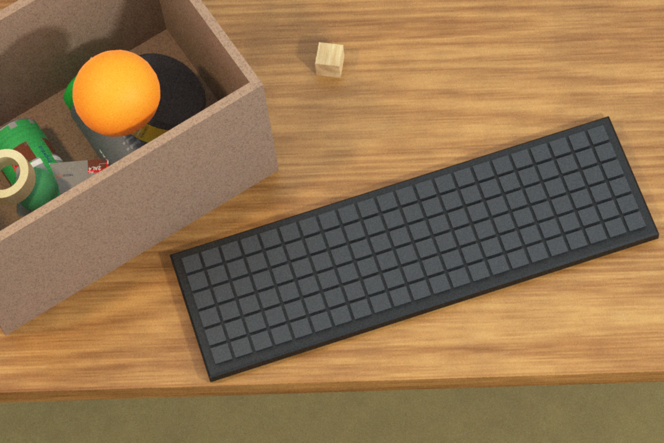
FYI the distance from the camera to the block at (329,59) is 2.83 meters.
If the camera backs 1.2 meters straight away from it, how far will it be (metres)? 4.03 meters
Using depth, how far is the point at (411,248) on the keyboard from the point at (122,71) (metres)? about 0.41 meters
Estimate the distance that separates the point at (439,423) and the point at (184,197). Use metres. about 1 meter
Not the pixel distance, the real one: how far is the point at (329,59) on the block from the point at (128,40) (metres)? about 0.26 meters
